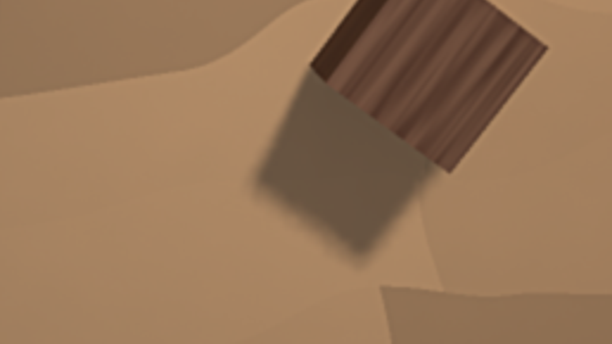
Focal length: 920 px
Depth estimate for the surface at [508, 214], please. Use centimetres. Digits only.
22
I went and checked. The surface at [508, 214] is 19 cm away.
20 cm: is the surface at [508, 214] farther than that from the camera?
No.
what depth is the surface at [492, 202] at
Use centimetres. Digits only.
19
